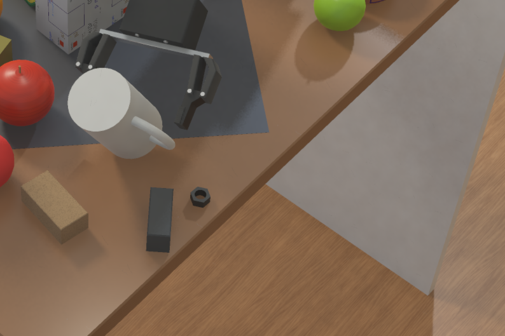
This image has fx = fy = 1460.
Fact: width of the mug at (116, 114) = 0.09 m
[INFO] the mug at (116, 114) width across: 0.09 m
